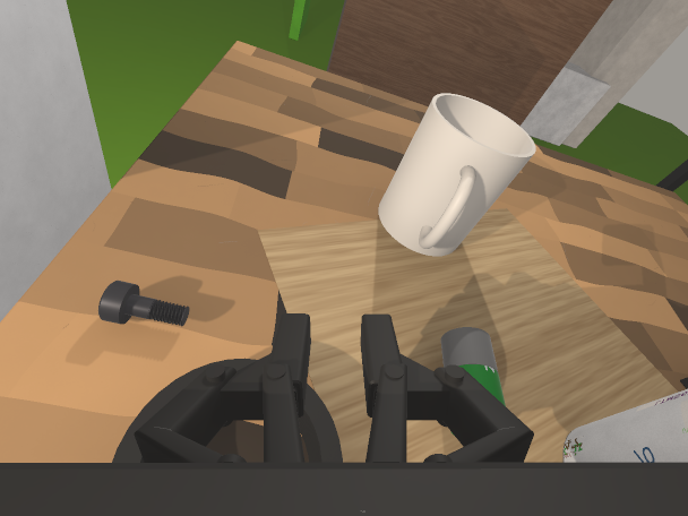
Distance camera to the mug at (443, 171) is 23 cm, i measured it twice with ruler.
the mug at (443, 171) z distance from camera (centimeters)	23
